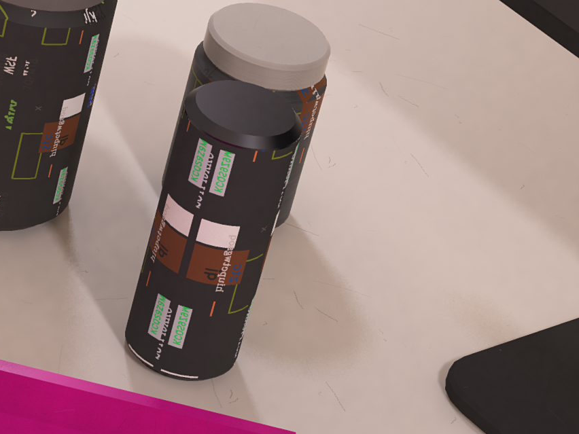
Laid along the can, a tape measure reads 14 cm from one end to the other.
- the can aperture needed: 5 cm
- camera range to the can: 125 cm
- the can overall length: 14 cm
